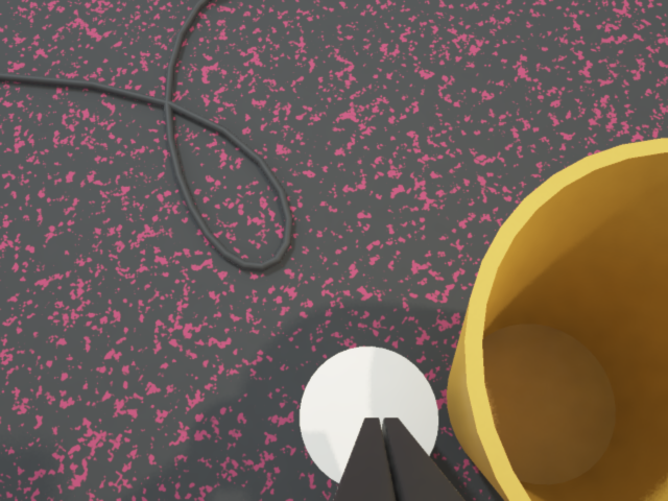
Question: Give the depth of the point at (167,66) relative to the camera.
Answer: 24.8 cm

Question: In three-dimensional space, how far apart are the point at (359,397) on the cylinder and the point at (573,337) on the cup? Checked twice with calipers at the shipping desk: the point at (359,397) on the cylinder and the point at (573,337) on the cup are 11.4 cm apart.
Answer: 11.4 cm

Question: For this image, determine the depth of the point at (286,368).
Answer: 20.8 cm

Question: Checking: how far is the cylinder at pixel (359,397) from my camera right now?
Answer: 12.3 cm

